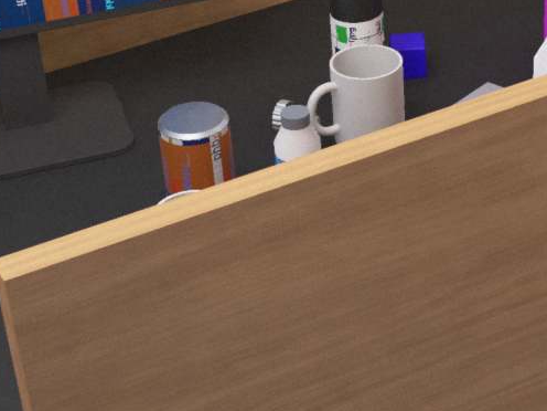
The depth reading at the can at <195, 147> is 65.1 inches.
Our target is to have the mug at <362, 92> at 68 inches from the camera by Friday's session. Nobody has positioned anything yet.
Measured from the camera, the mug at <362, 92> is 69.3 inches away.
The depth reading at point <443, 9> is 81.8 inches.
